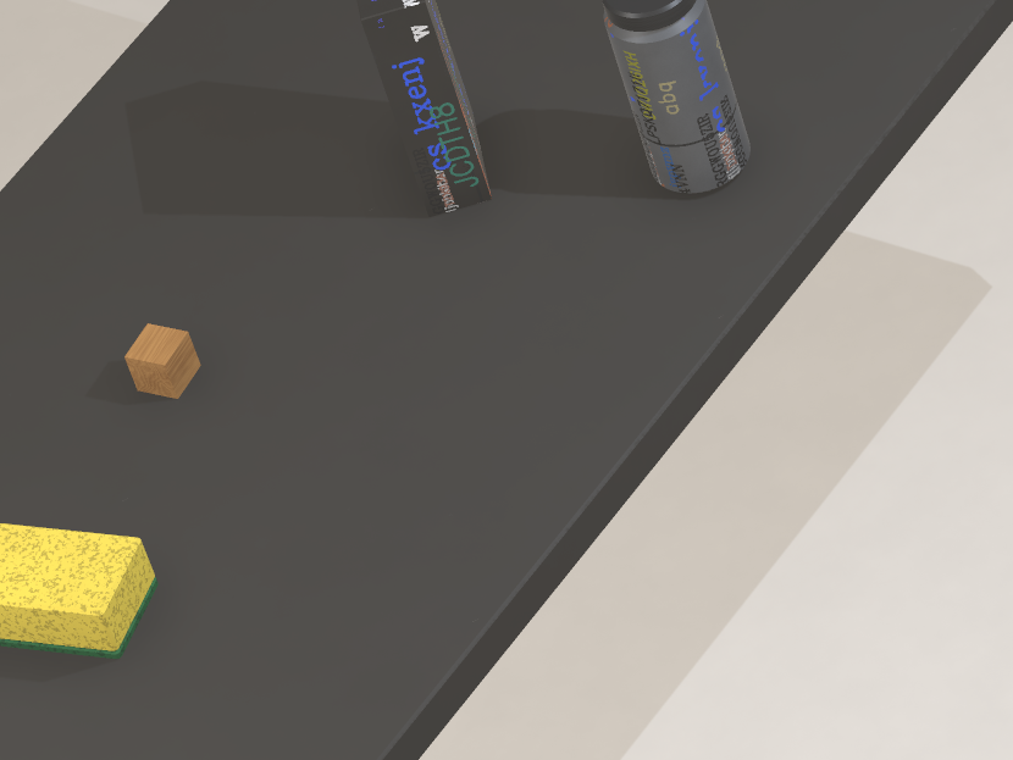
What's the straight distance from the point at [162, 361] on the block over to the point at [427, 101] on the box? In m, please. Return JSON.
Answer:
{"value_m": 0.22}
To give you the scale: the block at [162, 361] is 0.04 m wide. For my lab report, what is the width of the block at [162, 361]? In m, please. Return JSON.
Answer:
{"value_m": 0.04}
